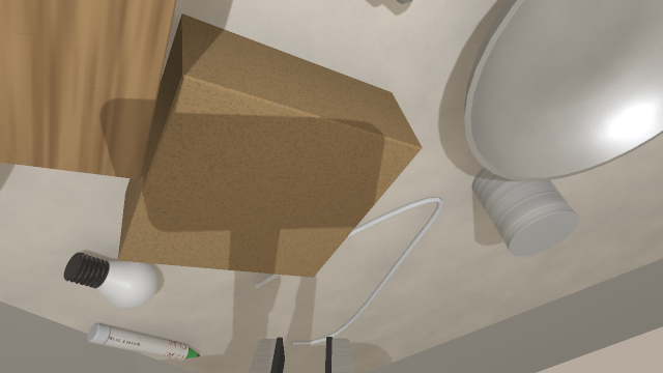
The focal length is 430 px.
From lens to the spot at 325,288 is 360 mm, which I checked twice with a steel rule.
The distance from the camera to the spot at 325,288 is 360 mm.
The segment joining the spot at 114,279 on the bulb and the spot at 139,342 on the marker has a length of 110 mm.
